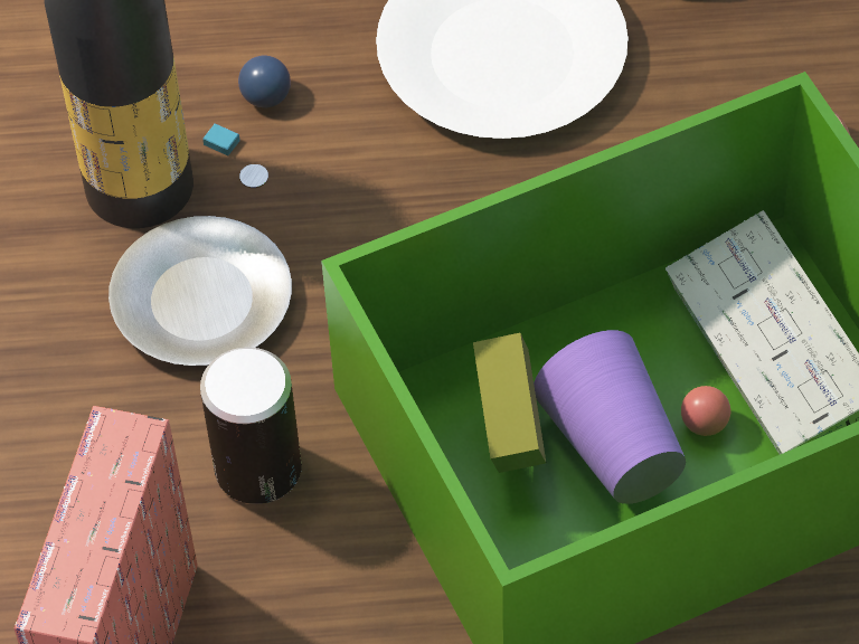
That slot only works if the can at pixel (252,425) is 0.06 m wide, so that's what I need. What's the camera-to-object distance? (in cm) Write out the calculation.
Actual size ≈ 6.4 cm
Opposite edges: (207, 431), (295, 420)
Size in pixels = √((295 - 207)² + (431 - 420)²) = 89 px
Focal length ≈ 2840 px
Distance from the camera = focal length · actual size / size in pixels = 2840 · 6.4 / 89 = 204.2 cm
